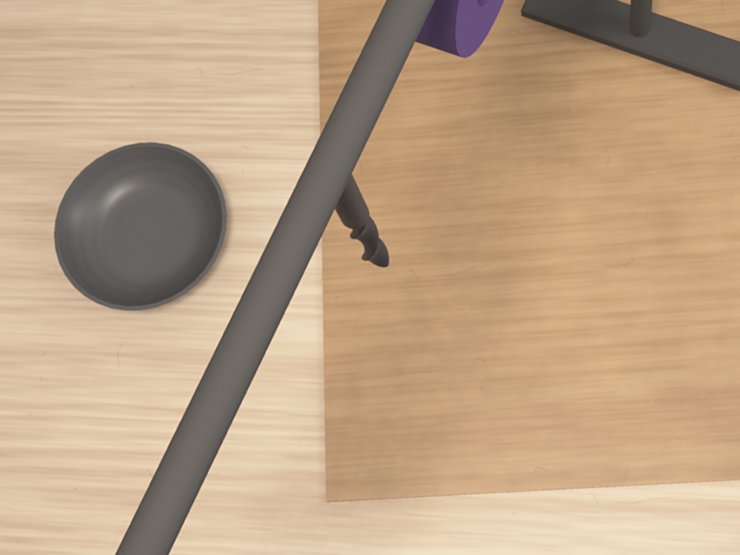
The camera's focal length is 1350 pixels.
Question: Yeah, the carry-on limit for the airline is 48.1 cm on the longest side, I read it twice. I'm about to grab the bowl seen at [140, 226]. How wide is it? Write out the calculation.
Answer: Distance ≈ 89.9 cm
Edge pixels: (77, 289), (202, 163)
Apparent size = √((202 - 77)² + (289 - 163)²) = 177 px
Physical size = distance × apparent size / focal length = 89.9 × 177 / 1350 = 11.8 cm
